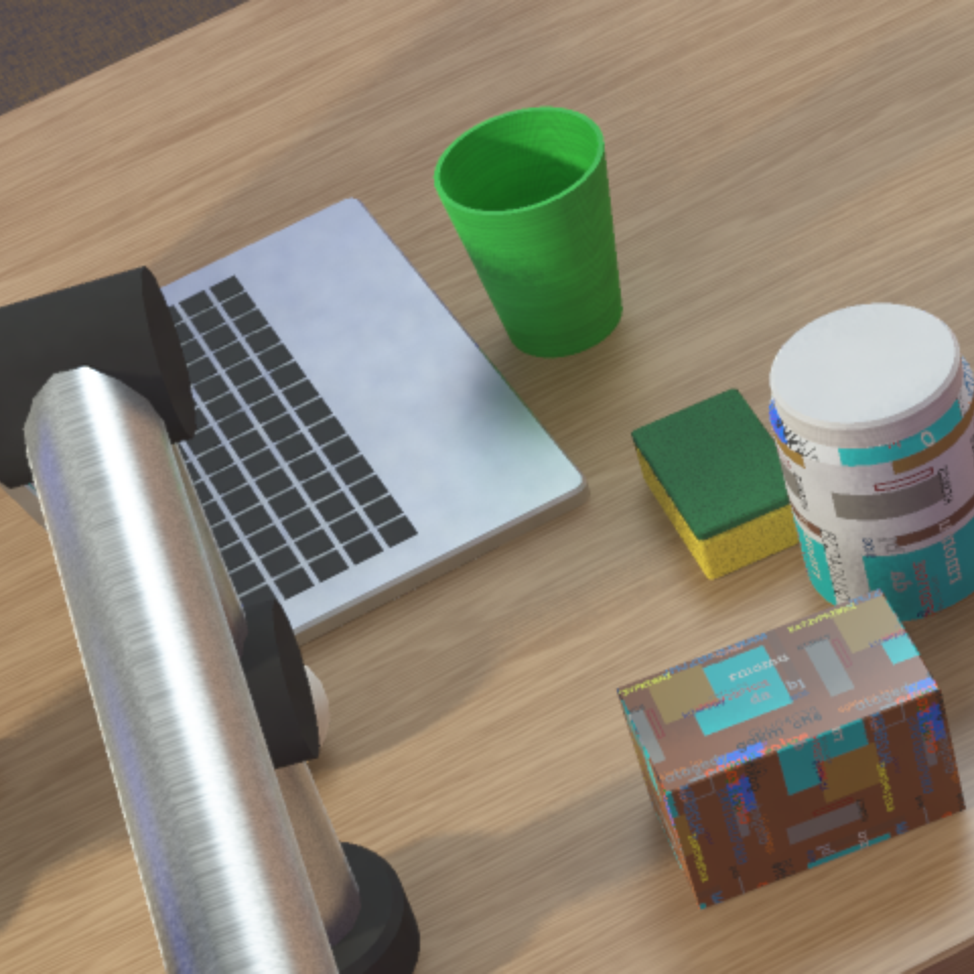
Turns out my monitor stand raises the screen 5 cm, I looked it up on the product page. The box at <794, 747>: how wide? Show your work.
Distance from the camera ≈ 119.9 cm
Edge pixels: (653, 801), (939, 692)
Apparent span = sqrt((939 - 653)^2 + (801 - 692)^2) = 306 px
Focal length ≈ 2950 px
Physical span = distance from the camera * apparent span / focal length = 119.9 * 306 / 2950 = 12.4 cm
